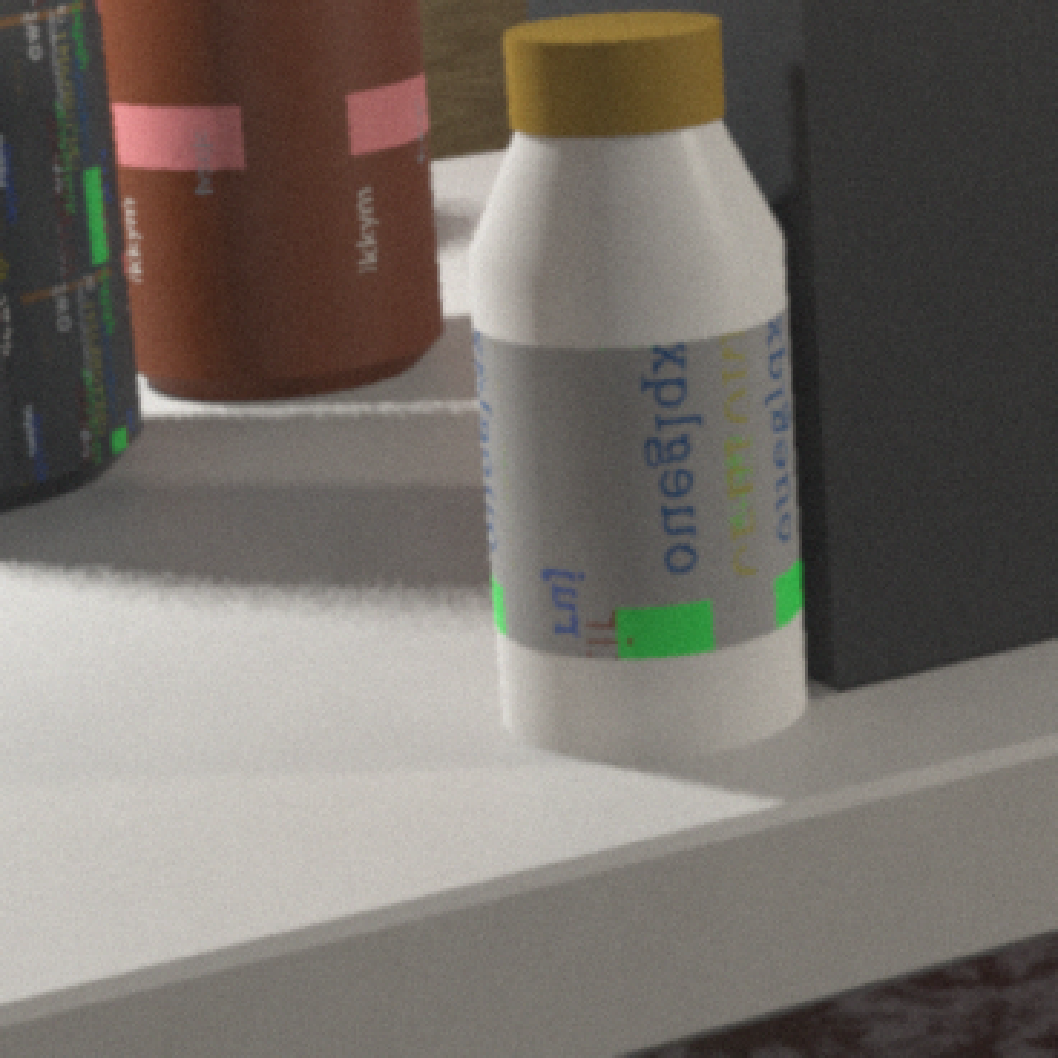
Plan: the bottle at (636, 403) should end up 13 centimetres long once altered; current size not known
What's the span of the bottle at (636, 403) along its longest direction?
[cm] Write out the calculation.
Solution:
Distance from the camera ≈ 44.0 cm
Edge pixels: (612, 16), (655, 759)
Span in pixels = √((655 - 612)² + (759 - 16)²) = 744 px
Focal length ≈ 3170 px
Actual span = distance from the camera · span in pixels / focal length = 44.0 · 744 / 3170 = 10.3 cm
